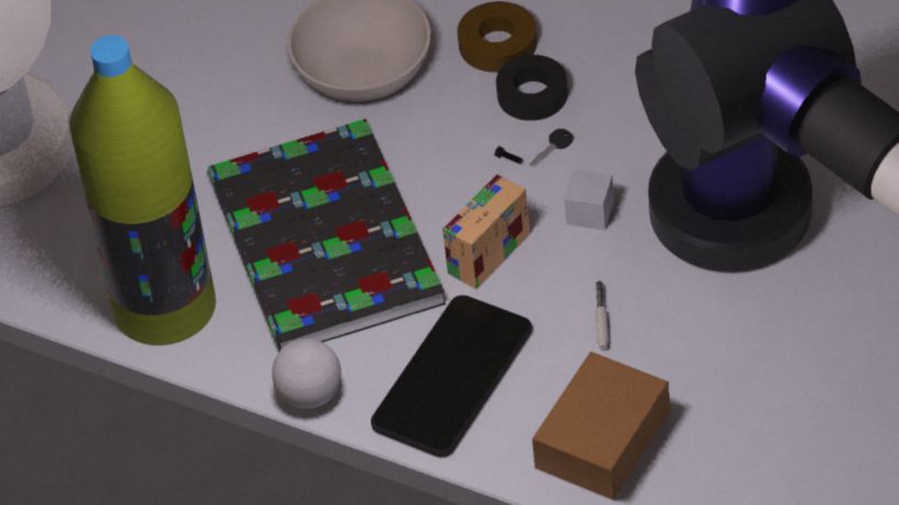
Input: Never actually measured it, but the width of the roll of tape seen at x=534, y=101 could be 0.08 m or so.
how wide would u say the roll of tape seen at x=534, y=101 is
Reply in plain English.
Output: 0.06 m or so.
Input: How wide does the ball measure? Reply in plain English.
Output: The ball: about 0.06 m.
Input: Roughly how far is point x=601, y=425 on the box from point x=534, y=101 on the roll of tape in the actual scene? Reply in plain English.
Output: It comes to 0.38 m.
